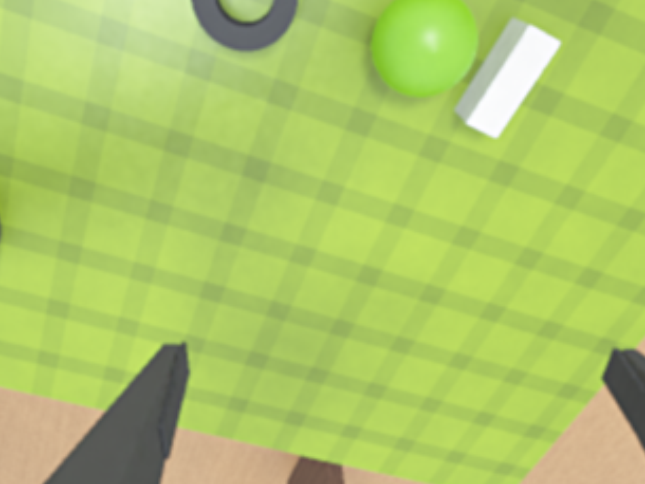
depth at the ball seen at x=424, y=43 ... 28.9 cm
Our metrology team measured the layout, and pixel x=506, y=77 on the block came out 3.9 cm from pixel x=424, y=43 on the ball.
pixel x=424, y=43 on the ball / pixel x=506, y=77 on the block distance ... 3.9 cm
